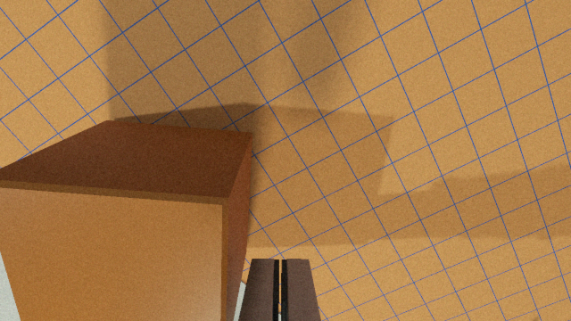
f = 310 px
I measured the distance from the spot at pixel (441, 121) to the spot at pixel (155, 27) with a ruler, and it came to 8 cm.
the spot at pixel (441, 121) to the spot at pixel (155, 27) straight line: 8 cm
